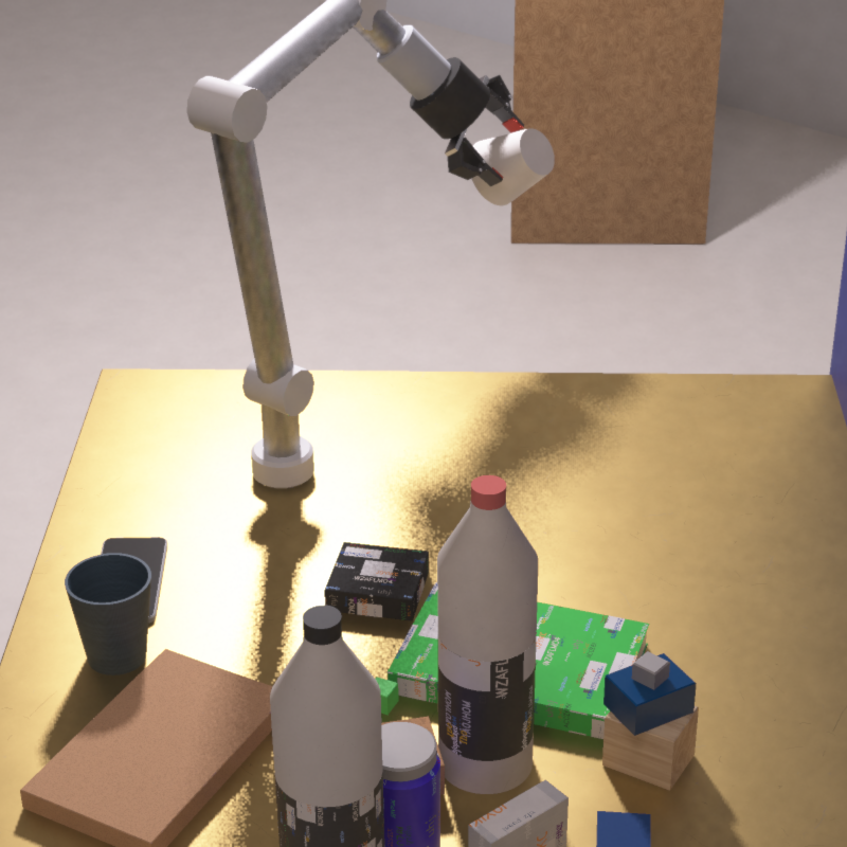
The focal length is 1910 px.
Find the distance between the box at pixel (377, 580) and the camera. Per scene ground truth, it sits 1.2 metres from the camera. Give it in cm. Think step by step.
Distance = 120.0 cm (from the question)
Answer: 120.0 cm
